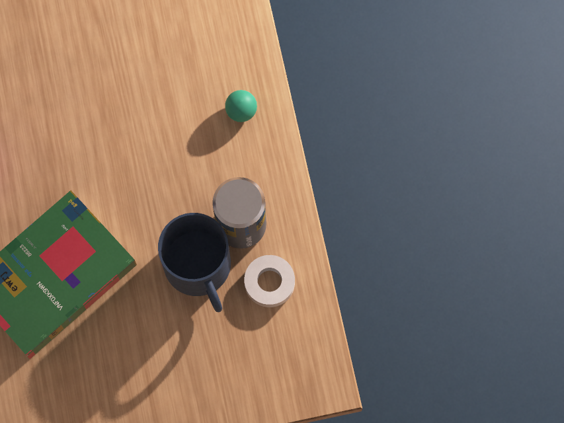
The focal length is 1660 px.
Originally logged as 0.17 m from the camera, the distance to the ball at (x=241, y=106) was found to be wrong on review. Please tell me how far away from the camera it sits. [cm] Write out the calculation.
Real size ≈ 4.2 cm
Edge pixels: (225, 106), (256, 106)
Size in the image = 256 − 225 = 31 px
Distance from the camera = focal length × real size / size in the image = 1660 × 4.2 / 31 = 224.9 cm
